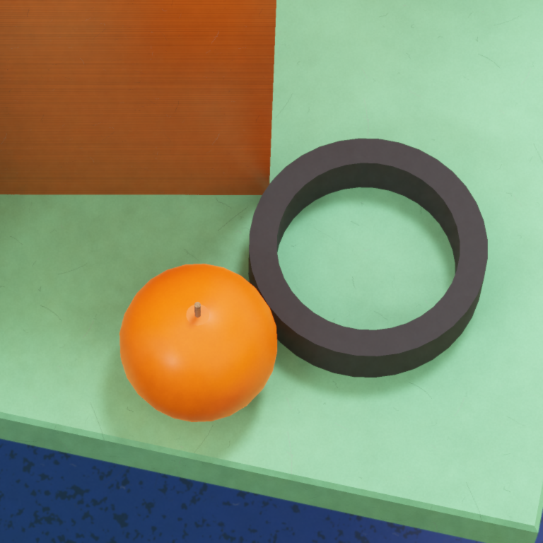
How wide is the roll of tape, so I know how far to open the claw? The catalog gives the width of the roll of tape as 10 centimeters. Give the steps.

Actual size ≈ 10.0 cm (given)
Answer: 10.0 cm
